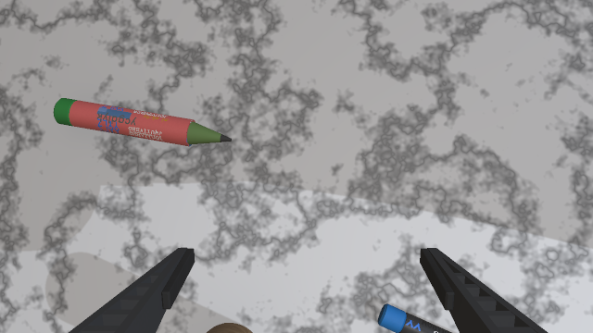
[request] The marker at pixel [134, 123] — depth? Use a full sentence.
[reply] The marker at pixel [134, 123] is at a depth of 0.24 metres.
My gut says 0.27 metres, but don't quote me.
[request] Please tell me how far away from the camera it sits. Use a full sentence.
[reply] Along the camera's viewing axis, the marker at pixel [134, 123] is 0.24 metres out.
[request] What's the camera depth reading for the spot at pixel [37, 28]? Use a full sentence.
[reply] The spot at pixel [37, 28] is at a depth of 0.26 metres.
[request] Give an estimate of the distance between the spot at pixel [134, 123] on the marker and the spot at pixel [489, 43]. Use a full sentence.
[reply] Measured in 3D, the distance from the spot at pixel [134, 123] on the marker to the spot at pixel [489, 43] is 0.18 metres.
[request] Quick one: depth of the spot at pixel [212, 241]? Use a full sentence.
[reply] The spot at pixel [212, 241] has a depth from the camera of 0.24 metres.
